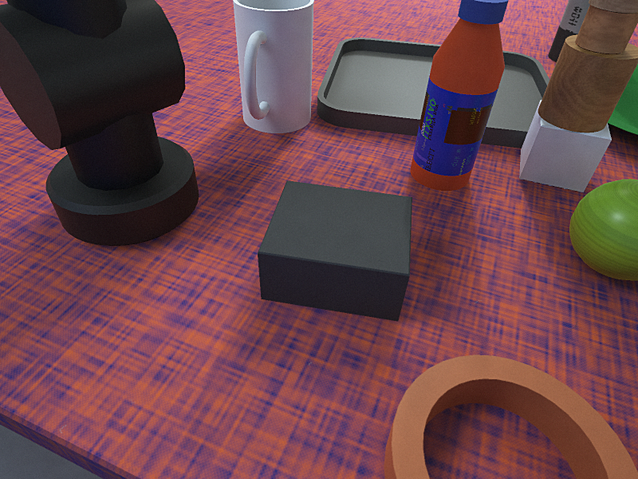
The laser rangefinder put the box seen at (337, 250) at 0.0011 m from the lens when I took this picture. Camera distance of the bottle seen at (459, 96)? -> 0.316 m, roughly.
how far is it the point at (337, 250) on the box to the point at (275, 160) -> 0.17 m or so.
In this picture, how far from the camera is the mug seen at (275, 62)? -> Depth: 0.385 m.
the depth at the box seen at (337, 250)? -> Roughly 0.252 m. The 0.0011 m figure must have the wrong number or unit.
